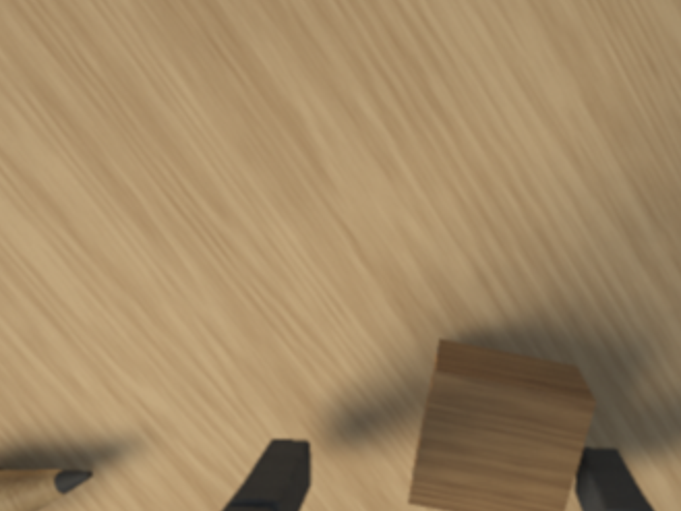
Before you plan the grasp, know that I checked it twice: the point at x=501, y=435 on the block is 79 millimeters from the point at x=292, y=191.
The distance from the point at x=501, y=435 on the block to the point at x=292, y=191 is 79 millimeters.
